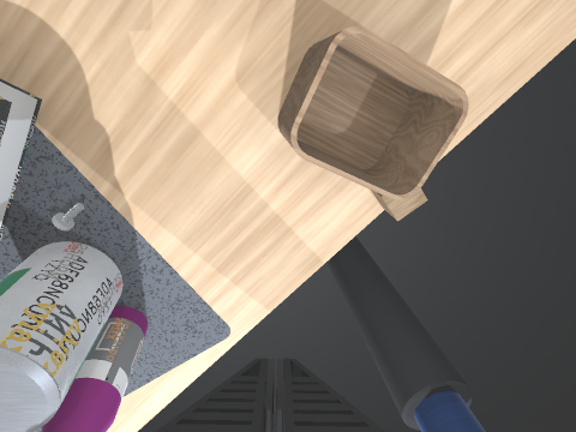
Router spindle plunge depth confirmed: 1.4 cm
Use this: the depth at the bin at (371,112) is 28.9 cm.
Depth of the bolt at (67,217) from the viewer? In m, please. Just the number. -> 0.277
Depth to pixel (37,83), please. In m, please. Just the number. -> 0.242
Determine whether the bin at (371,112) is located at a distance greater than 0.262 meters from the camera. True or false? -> True.
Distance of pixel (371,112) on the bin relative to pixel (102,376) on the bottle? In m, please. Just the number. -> 0.342
